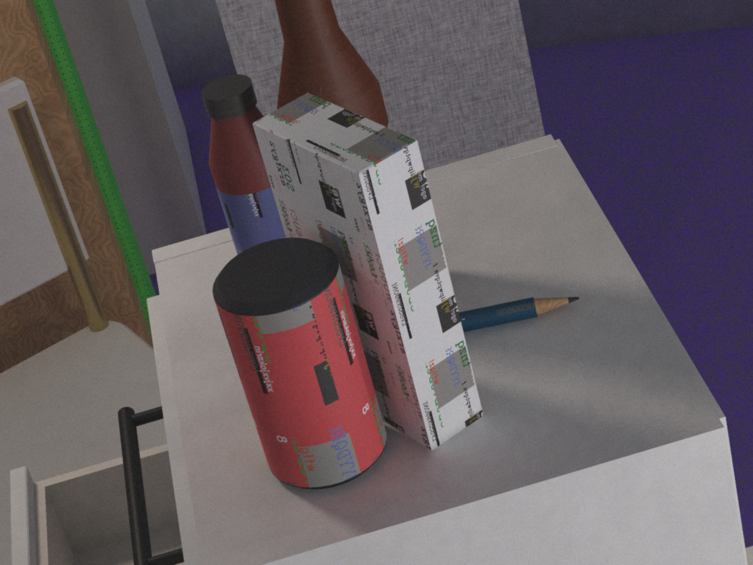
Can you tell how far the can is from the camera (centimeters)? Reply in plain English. The can has a depth from the camera of 92.2 centimetres.
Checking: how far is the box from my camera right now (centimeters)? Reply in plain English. The box is at a depth of 91 centimetres.
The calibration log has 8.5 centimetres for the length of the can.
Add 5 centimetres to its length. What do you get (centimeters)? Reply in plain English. It works out to 13.5 centimetres.
